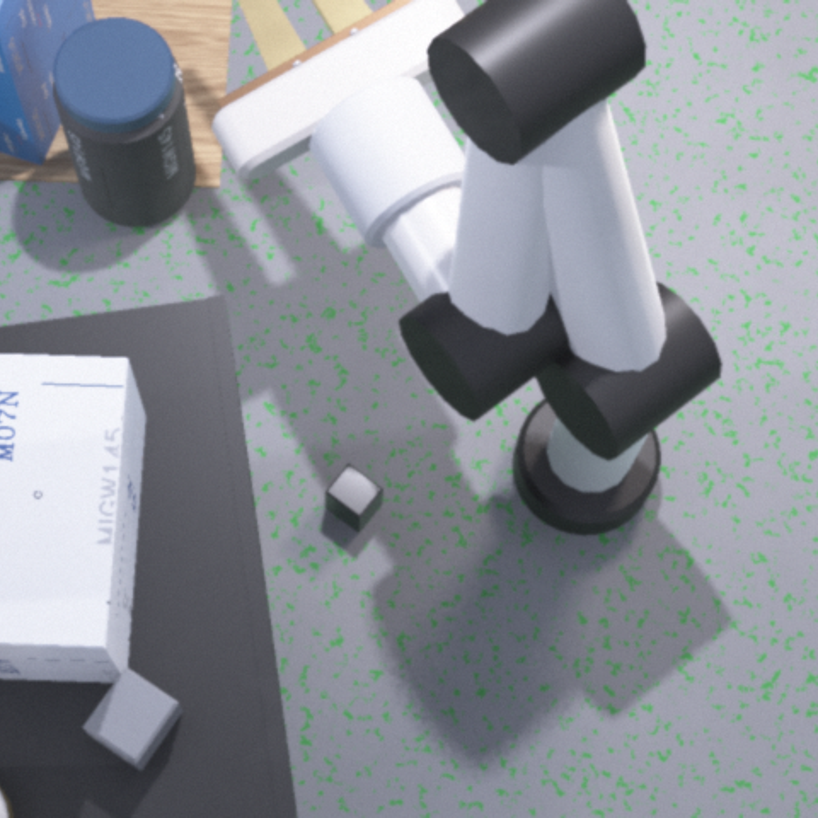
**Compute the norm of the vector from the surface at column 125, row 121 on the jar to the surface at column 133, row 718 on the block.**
~391 mm

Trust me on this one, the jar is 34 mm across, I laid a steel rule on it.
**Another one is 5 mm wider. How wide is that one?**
39 mm

